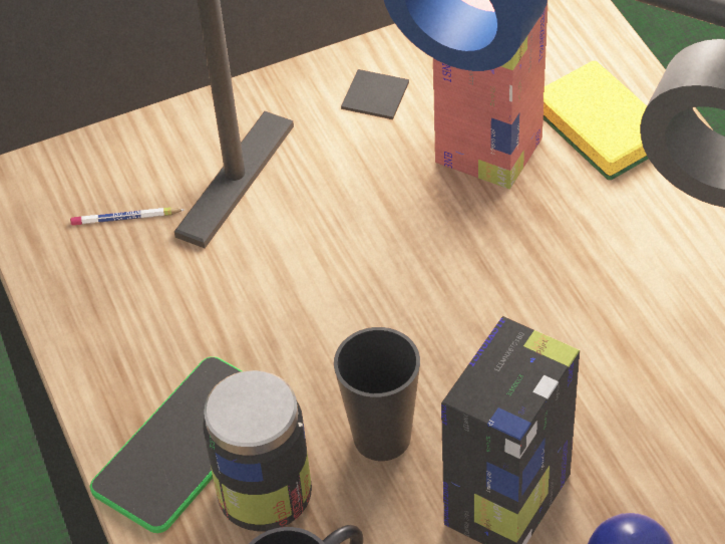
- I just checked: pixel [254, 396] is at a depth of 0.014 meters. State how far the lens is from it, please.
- That 0.014 meters doesn't fit this picture. I'd estimate 1.3 meters.
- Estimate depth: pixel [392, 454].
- 1.39 meters
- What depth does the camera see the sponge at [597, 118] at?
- 1.59 meters
